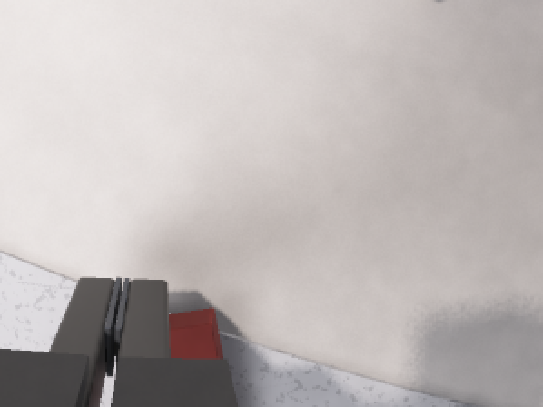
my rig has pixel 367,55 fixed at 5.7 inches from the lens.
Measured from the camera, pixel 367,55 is 5.7 inches away.
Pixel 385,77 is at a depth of 5.7 inches.
